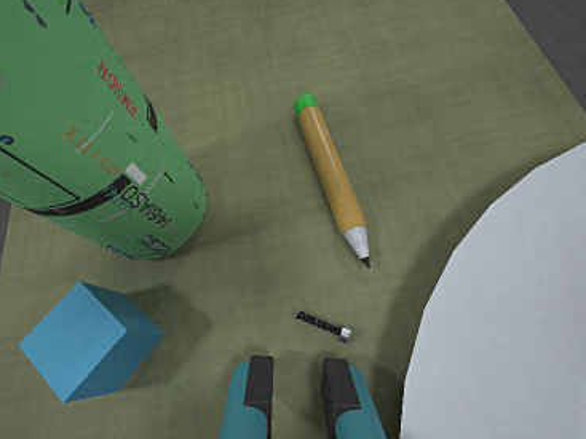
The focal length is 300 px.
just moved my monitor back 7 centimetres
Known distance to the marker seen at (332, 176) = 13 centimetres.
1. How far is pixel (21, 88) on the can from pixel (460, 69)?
18 centimetres.
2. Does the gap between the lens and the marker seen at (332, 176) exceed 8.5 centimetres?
Yep.
